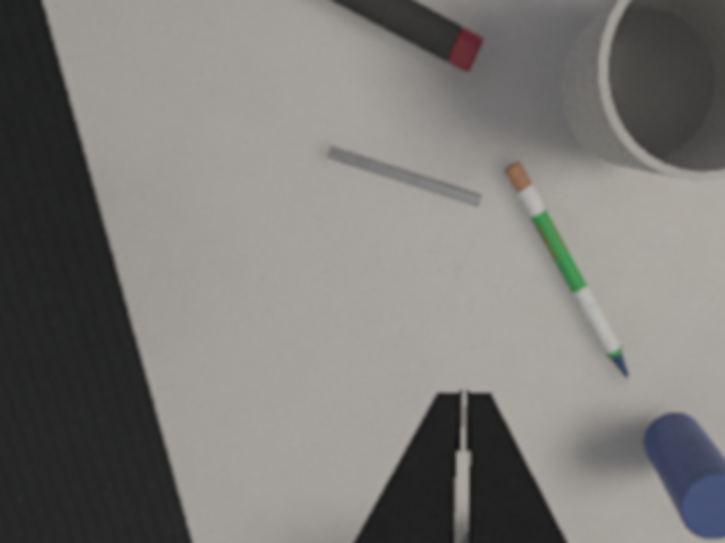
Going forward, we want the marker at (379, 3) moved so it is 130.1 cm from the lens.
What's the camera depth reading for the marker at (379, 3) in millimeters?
295 mm
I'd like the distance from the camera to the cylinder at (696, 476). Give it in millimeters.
263 mm
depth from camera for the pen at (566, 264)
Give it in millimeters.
310 mm
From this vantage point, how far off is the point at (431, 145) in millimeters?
319 mm
